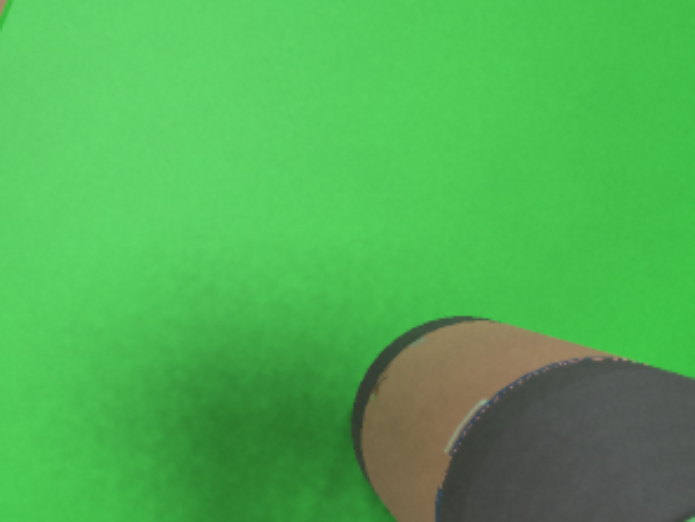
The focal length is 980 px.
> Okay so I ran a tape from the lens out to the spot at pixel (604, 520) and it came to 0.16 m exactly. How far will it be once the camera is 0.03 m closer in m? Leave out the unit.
0.13
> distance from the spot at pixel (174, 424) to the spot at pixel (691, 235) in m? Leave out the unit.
0.154
